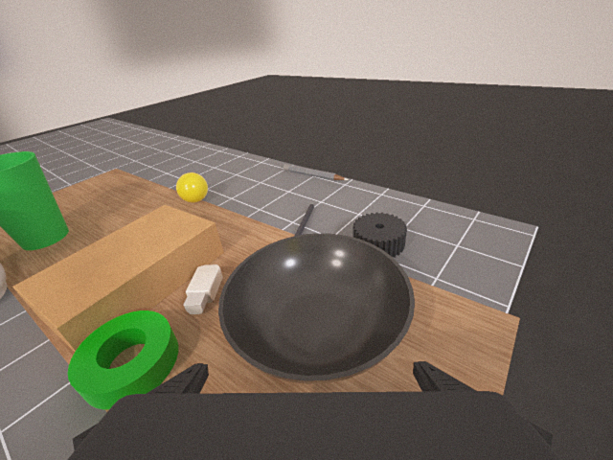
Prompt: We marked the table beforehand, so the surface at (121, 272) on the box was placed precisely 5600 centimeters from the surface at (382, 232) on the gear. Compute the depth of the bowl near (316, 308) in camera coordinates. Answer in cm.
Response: 25 centimeters

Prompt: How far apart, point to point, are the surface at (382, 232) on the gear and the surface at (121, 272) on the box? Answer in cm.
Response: 5600 centimeters can't be right. It looks like about 23 centimeters.

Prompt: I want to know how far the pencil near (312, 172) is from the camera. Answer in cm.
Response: 45.8 centimeters

